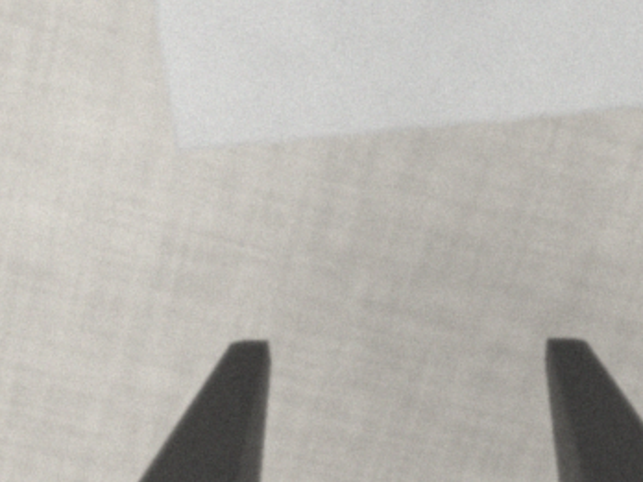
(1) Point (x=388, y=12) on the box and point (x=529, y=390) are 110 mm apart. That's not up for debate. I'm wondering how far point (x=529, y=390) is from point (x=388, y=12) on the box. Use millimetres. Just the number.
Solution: 110
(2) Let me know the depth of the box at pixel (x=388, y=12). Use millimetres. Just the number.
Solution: 153
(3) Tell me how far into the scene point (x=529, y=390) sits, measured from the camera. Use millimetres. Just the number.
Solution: 225
